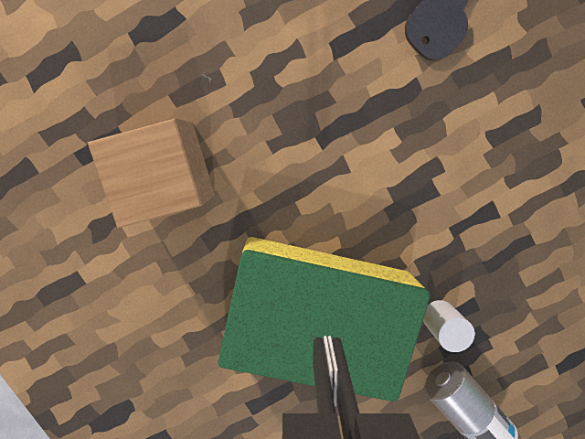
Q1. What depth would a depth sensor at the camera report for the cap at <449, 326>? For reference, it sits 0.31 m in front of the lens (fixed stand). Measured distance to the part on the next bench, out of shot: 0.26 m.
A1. 0.31 m

